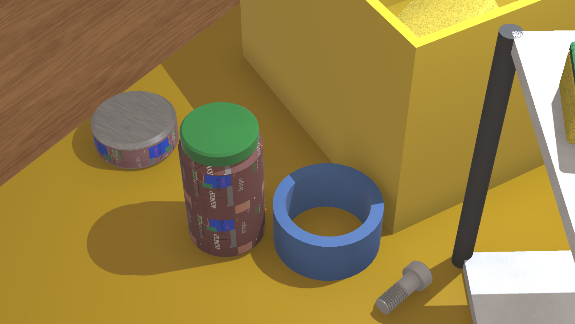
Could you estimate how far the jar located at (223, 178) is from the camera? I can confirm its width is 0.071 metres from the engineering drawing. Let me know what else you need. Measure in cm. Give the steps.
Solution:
Real size = 7.1 cm (as stated)
Edges: (182, 180), (264, 178)
Size in pixels = √((264 − 182)² + (180 − 178)²) = 82 px
Focal length ≈ 900 px
Depth = focal length × real size / size in pixels = 900 × 7.1 / 82 = 77.9 cm
